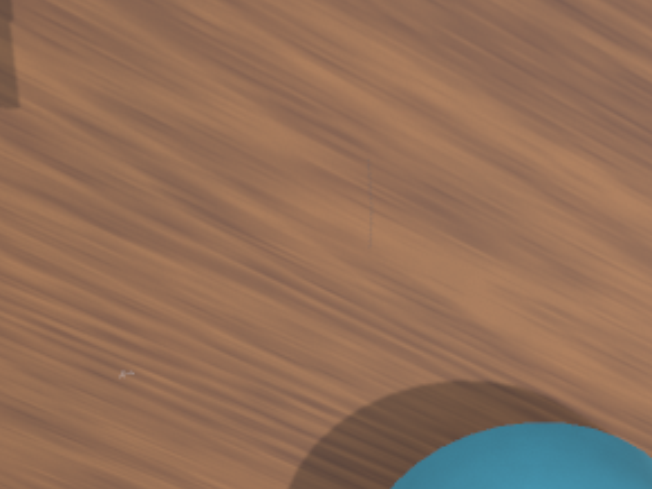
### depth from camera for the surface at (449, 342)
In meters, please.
approximately 0.294 m

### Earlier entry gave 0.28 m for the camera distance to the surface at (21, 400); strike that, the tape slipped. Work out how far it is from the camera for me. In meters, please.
approximately 0.299 m

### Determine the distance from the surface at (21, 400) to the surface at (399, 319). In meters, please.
approximately 0.119 m

